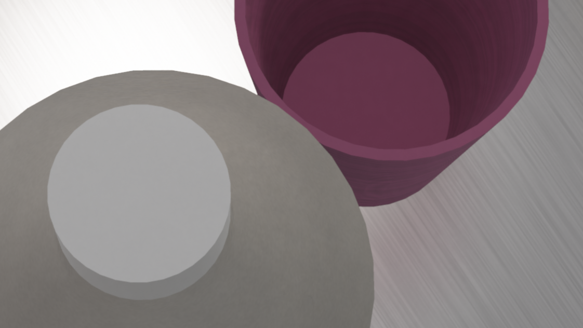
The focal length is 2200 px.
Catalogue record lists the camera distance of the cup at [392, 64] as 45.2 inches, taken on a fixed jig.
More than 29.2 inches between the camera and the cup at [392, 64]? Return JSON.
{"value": true}
